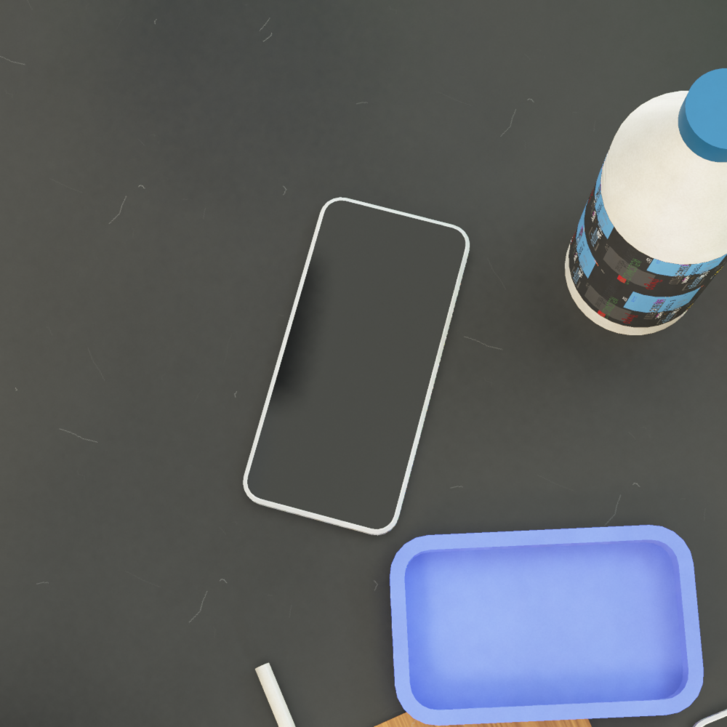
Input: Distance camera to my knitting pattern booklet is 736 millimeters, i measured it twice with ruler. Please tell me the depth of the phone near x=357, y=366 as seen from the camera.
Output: Around 674 millimeters
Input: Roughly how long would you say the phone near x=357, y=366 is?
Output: Around 153 millimeters
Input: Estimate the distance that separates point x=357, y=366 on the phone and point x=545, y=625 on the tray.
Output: Around 147 millimeters
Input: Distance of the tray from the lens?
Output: Around 649 millimeters
